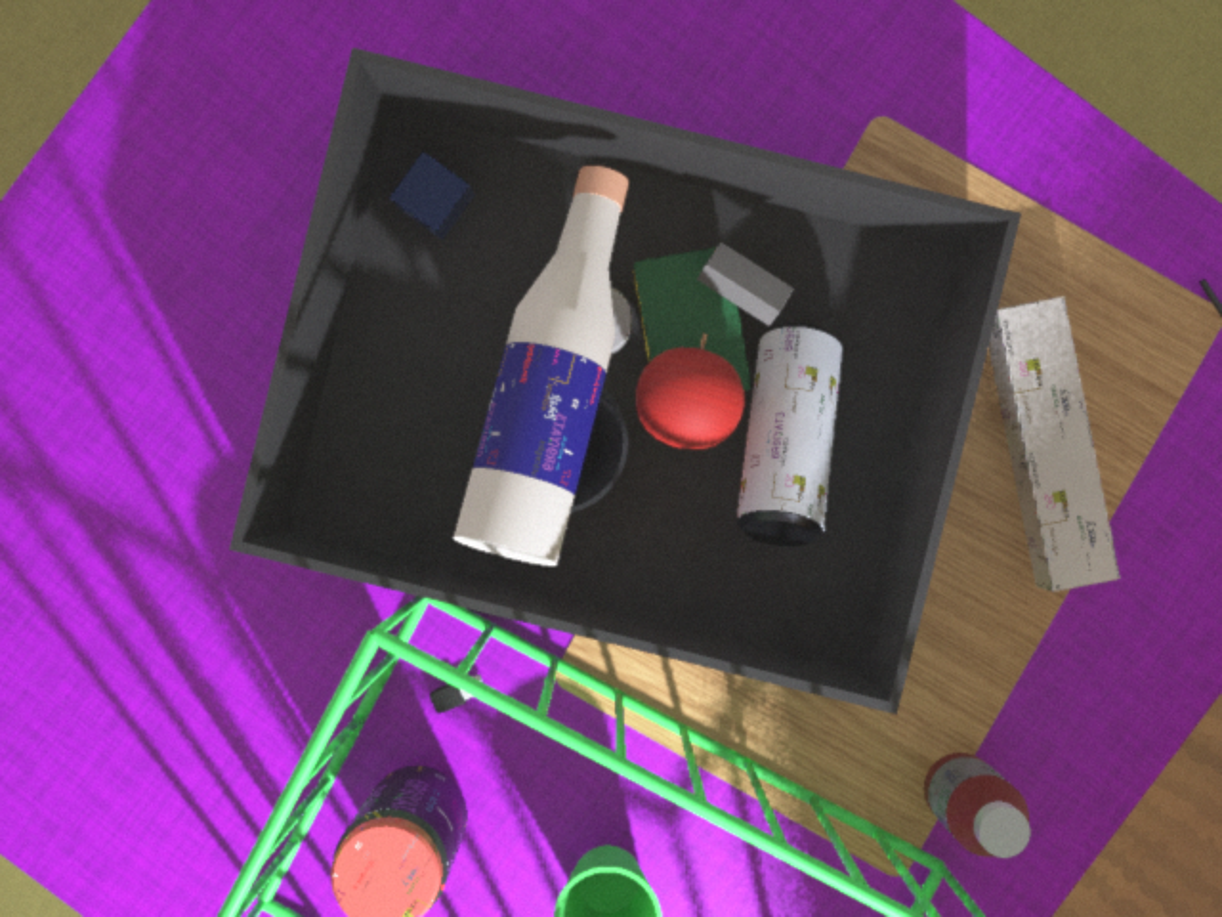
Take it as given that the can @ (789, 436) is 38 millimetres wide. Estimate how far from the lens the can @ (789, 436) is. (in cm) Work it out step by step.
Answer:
True span ≈ 3.8 cm (given)
Opposite edges: (748, 430), (832, 439)
Span in the image = √((832 − 748)² + (439 − 430)²) = 84 px
Focal length ≈ 1380 px
Distance from the camera = focal length × true span / span in the image = 1380 × 3.8 / 84 = 62.4 cm
